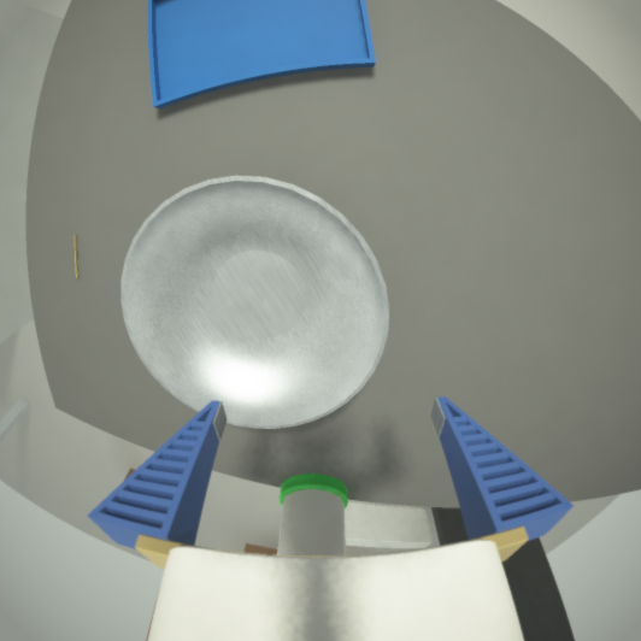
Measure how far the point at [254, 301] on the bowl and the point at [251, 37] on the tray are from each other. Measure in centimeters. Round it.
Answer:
21 cm
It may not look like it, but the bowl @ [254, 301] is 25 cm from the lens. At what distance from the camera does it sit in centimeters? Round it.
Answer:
25 cm
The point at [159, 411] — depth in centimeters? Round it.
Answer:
32 cm
